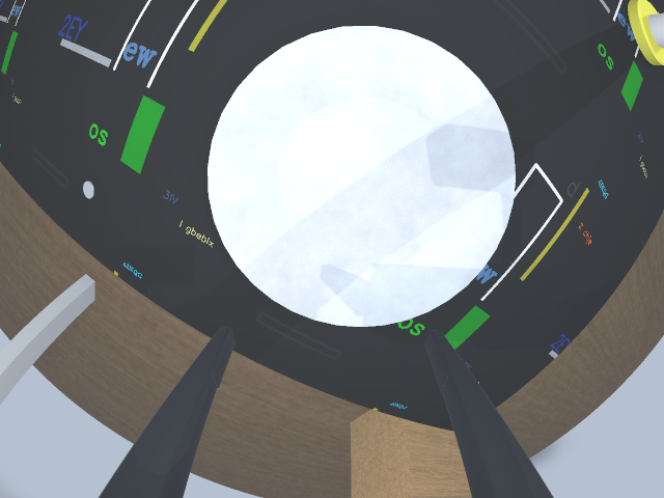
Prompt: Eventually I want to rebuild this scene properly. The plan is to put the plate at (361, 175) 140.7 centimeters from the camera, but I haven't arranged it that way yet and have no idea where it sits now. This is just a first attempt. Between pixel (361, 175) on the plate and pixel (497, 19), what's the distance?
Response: 18 centimeters.

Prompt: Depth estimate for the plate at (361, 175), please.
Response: 19.2 centimeters.

